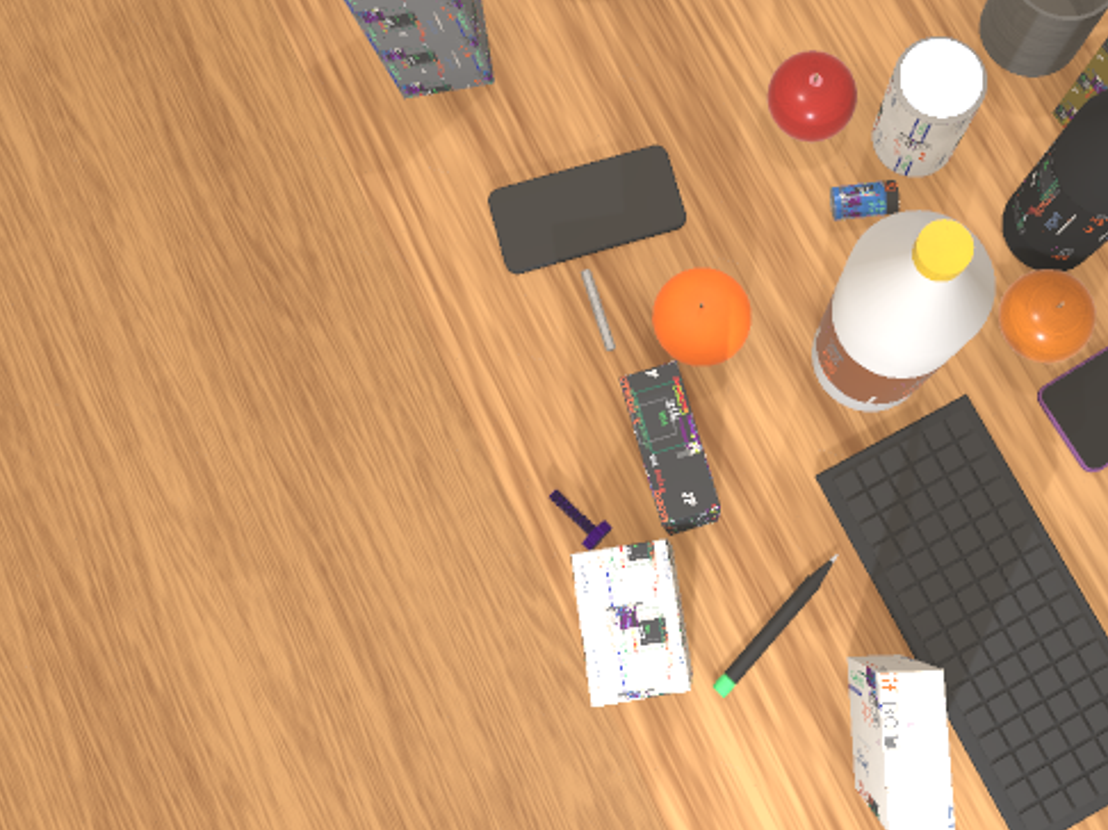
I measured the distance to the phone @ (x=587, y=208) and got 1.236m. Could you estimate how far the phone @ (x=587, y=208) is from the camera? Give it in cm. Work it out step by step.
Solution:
Depth = 123.6 cm (your figure)
No estimate is needed, so the answer is 123.6 cm.
